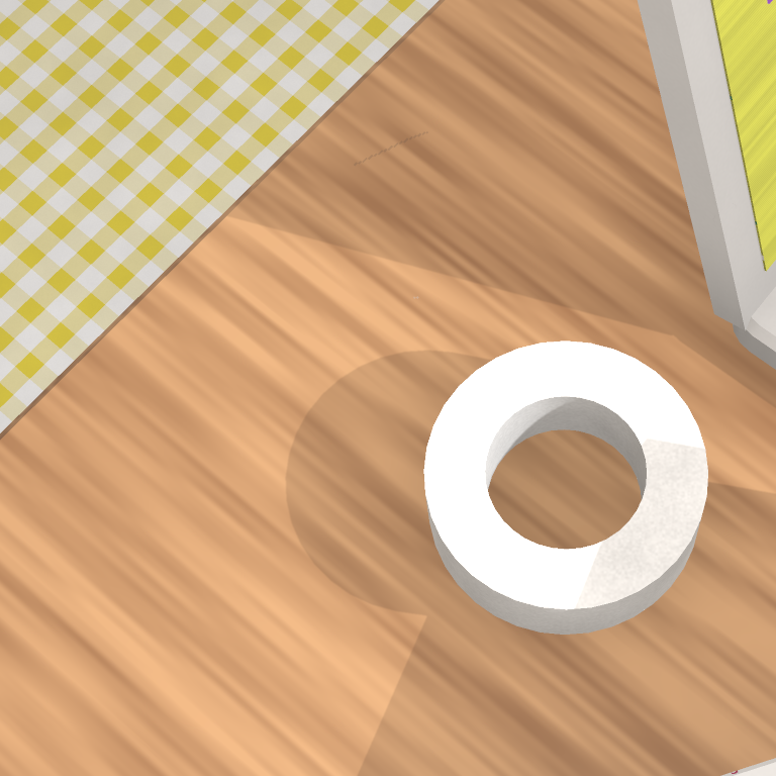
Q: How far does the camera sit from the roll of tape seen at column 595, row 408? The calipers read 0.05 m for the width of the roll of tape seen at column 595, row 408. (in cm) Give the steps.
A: Physical size: about 5.0 cm (your figure)
Edges: (425, 487), (706, 487)
Size in pixels = 706 - 425 = 281 px
Focal length: about 1970 px
Depth = focal length * physical size / size in pixels = 1970 * 5.0 / 281 = 35.1 cm
